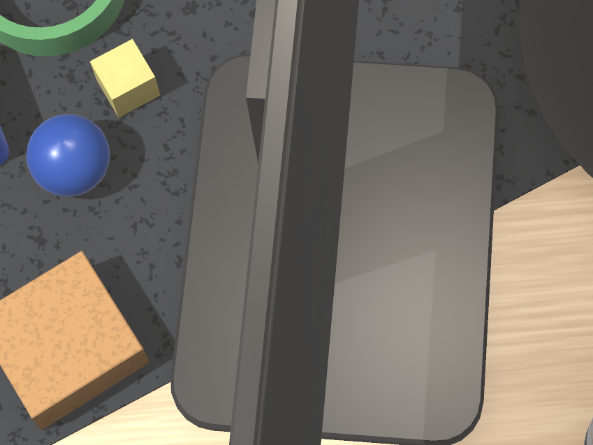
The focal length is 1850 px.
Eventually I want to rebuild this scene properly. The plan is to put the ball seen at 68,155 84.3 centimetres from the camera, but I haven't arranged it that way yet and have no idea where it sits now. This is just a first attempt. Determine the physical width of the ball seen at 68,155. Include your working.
Depth ≈ 102.6 cm
Endpoints: (38, 184), (97, 125)
Size in the image = √((97 − 38)² + (184 − 125)²) = 83 px
True size = depth × size in the image ÷ focal length = 102.6 × 83 ÷ 1850 = 4.6 cm
